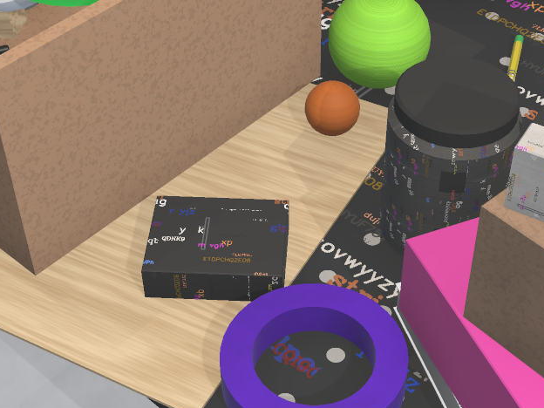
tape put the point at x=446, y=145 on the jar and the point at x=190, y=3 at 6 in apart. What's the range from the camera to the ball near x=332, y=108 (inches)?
24 in
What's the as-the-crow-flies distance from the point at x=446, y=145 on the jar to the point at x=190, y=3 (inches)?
6 in
